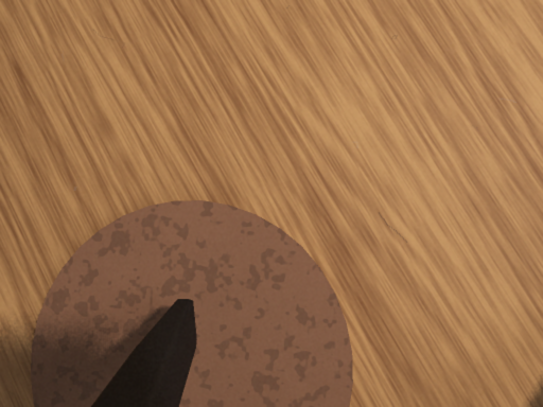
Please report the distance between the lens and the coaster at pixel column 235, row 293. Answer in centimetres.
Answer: roughly 11 centimetres
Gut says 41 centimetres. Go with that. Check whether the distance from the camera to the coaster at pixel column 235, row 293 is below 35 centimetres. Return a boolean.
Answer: true
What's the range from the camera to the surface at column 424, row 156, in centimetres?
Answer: roughly 11 centimetres
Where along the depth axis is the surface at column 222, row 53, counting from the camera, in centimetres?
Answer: roughly 12 centimetres
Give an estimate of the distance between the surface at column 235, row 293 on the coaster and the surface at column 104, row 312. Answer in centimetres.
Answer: roughly 4 centimetres
